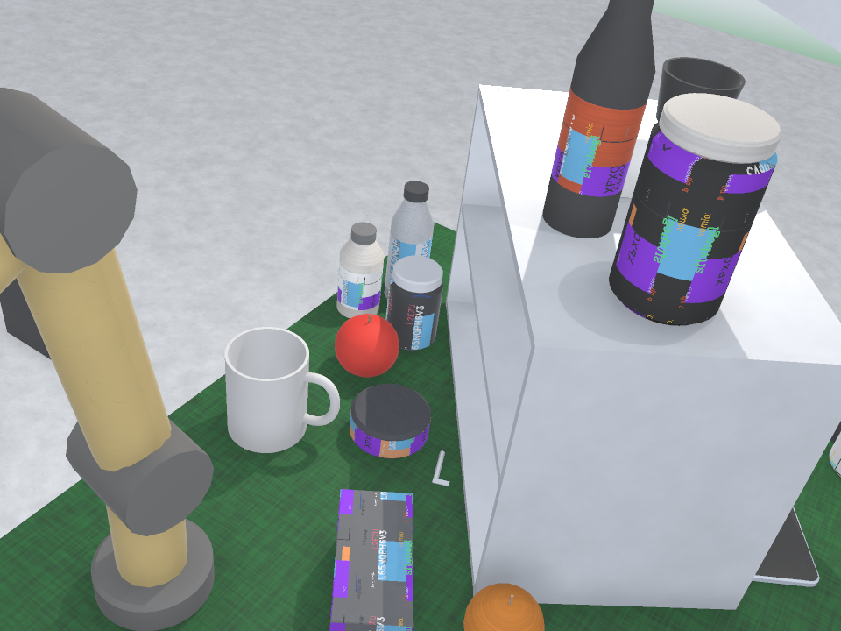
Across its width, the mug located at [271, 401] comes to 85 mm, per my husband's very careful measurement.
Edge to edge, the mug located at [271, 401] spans 85 mm.
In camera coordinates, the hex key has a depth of 714 mm.
